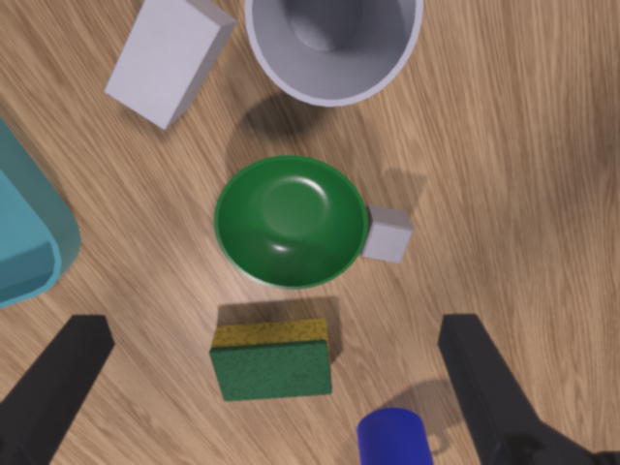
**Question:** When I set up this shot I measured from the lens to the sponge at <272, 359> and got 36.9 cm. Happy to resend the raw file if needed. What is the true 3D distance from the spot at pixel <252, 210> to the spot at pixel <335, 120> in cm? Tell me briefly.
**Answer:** I get 9.6 cm.

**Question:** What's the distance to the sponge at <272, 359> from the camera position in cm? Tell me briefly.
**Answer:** It's 36.9 cm away.

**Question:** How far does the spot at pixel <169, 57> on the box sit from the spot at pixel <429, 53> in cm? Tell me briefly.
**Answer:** It comes to 16.8 cm.

